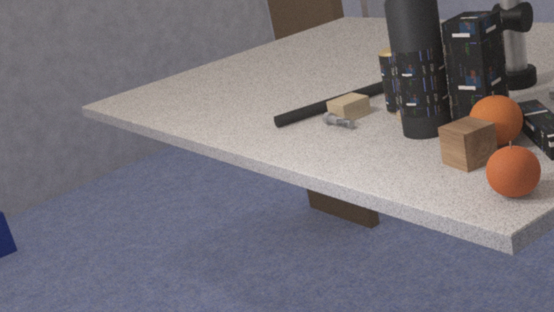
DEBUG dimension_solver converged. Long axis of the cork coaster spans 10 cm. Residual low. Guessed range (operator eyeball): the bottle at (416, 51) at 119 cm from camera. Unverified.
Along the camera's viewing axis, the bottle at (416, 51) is 123 cm out.
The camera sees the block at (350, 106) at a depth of 145 cm.
